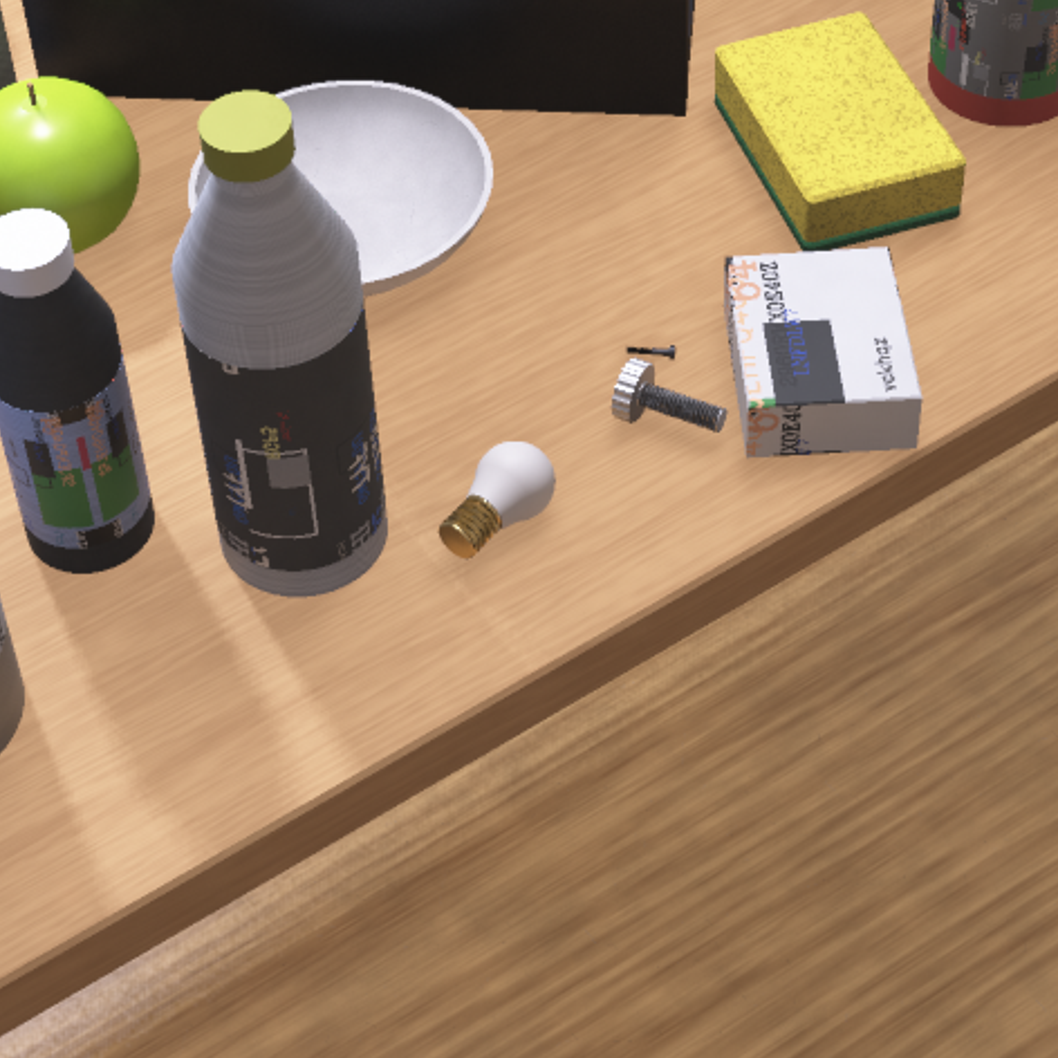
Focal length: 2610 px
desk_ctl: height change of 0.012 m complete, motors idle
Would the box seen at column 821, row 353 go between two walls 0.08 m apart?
Yes.
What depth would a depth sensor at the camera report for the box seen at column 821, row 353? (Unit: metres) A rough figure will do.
0.97
